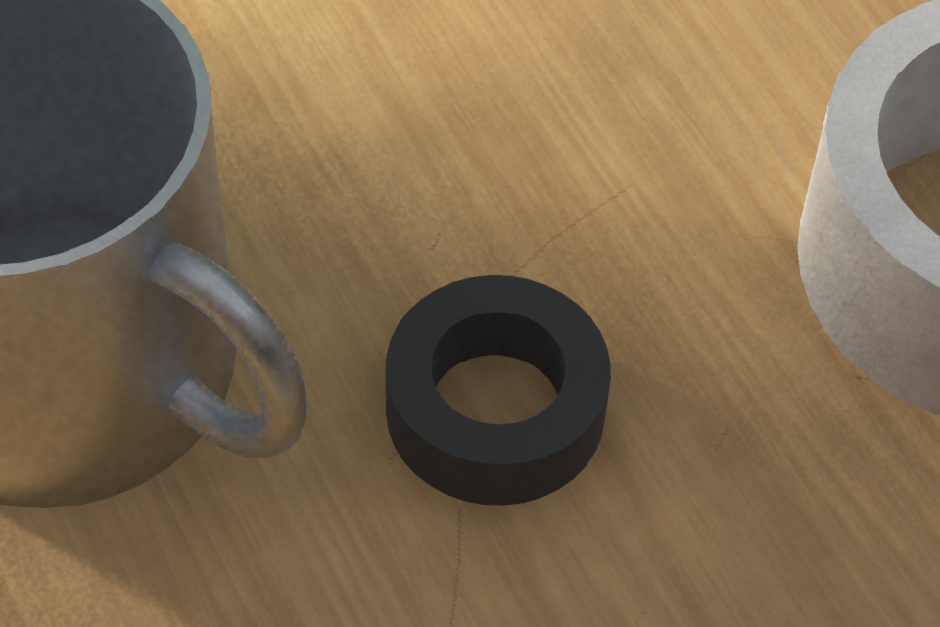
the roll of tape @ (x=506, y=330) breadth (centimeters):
5.3
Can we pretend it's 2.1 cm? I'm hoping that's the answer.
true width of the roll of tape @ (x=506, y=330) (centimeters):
5.3
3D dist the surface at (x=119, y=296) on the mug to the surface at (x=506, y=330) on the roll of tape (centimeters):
11.3
